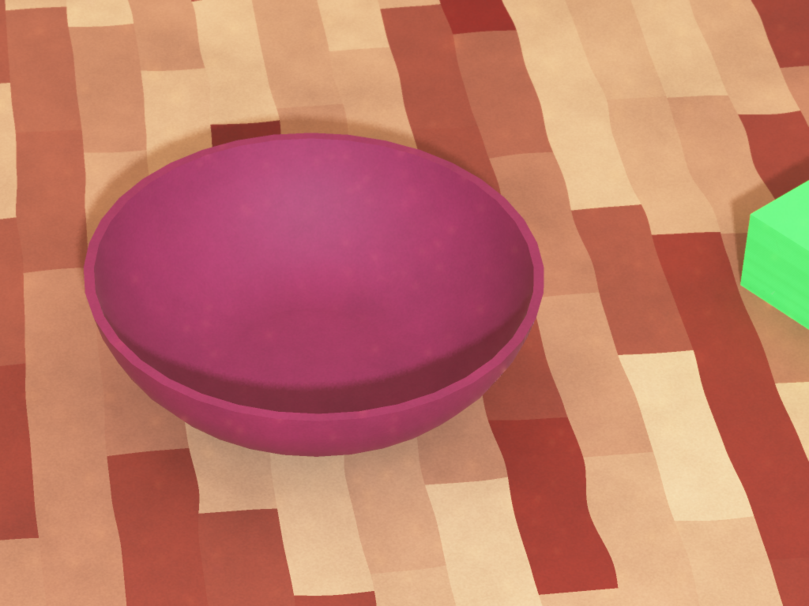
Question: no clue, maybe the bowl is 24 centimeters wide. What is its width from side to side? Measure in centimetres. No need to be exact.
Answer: 13

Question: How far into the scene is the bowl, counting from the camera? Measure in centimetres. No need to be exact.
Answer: 85

